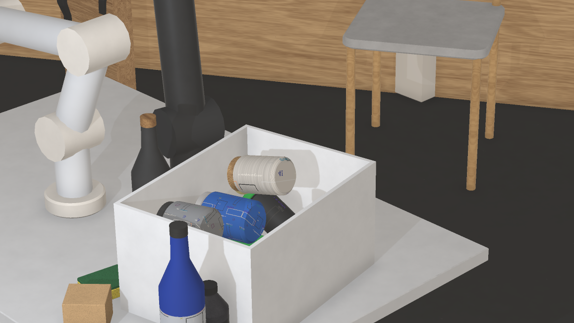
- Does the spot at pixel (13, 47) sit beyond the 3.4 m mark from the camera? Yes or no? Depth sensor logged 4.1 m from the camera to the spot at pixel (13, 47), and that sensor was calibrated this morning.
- Yes
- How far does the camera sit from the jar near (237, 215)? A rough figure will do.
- 2 m
